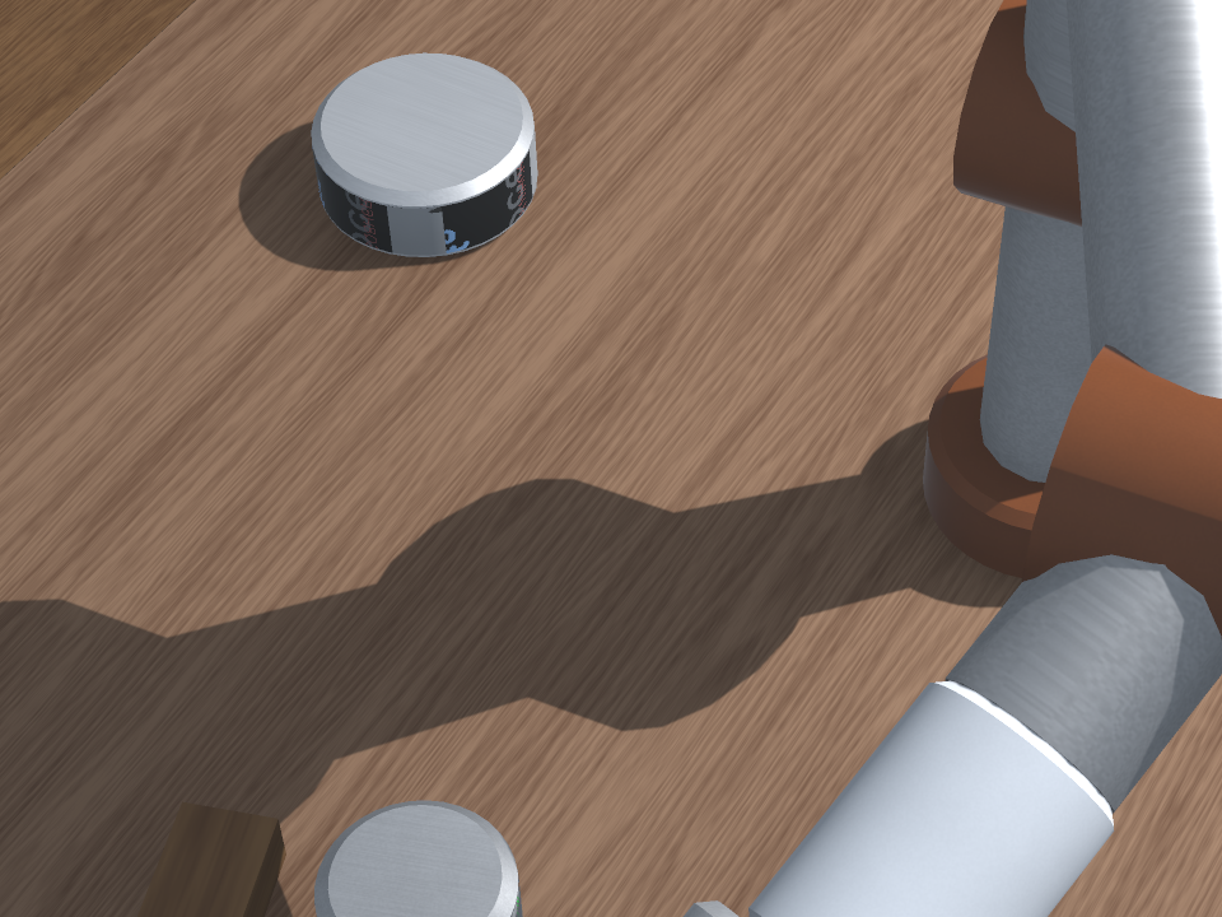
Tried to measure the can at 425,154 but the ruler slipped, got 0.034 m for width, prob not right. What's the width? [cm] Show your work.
Depth: about 101.3 cm
Edge pixels: (315, 165), (535, 145)
Apparent size = sqrt((535 - 315)^2 + (165 - 145)^2) = 221 px
Focal length: about 2670 px
True size = depth * apparent size / focal length = 101.3 * 221 / 2670 = 8.4 cm
